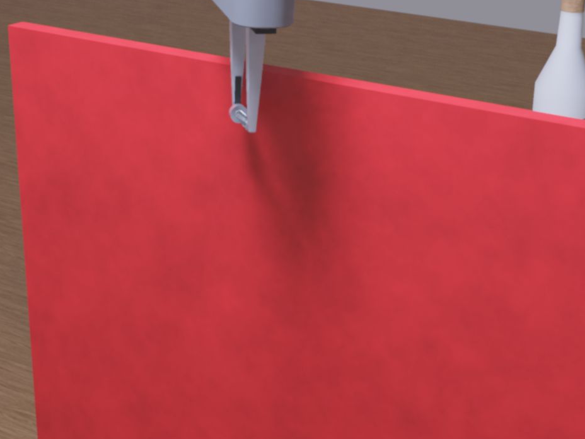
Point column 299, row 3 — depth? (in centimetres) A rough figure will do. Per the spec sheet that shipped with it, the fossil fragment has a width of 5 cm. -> ~669 cm.
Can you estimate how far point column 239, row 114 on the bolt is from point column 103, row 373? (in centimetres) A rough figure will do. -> ~37 cm.
